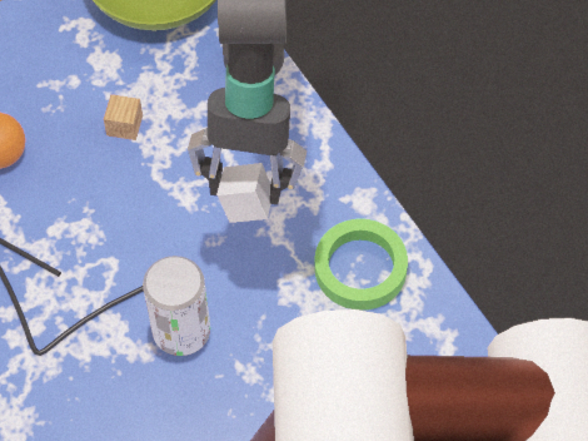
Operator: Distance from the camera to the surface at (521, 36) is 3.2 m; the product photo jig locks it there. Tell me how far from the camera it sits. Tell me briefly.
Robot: 3.2 m from the camera.
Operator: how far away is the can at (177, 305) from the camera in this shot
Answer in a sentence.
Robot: The depth is 1.78 m.
